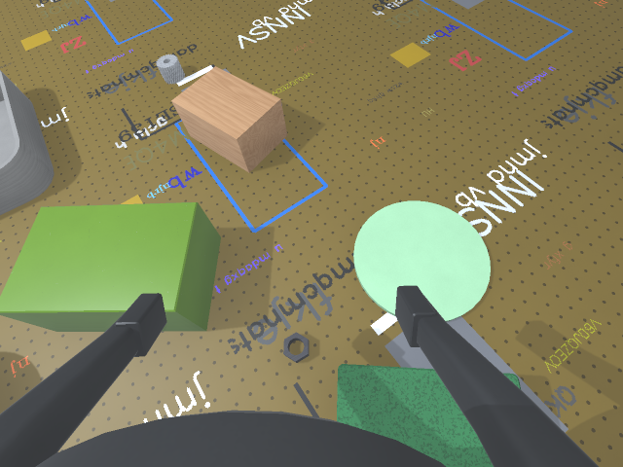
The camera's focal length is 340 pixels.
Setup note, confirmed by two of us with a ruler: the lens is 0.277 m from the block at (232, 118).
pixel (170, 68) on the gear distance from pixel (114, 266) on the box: 0.243 m
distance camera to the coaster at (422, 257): 0.249 m
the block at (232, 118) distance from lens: 0.277 m
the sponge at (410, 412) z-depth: 0.177 m
